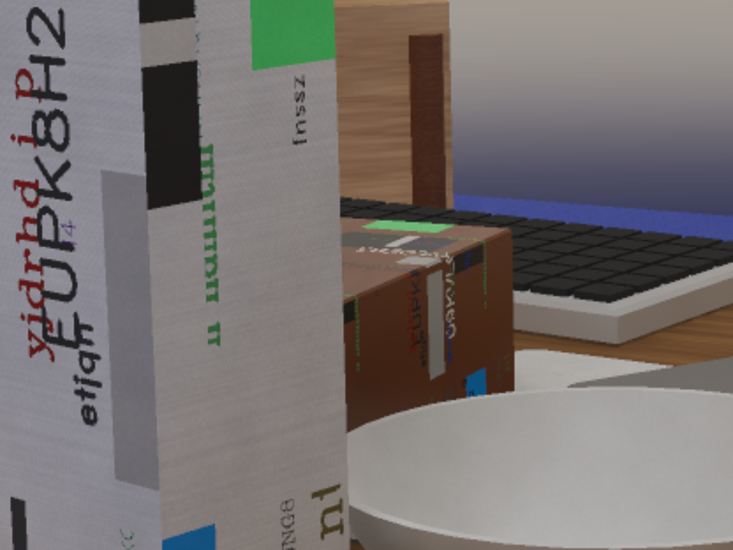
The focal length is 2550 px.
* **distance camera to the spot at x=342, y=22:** 201.4 centimeters.
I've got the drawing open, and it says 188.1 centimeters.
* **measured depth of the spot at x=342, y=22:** 188.1 centimeters.
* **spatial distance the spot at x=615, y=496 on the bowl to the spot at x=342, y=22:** 126.6 centimeters.
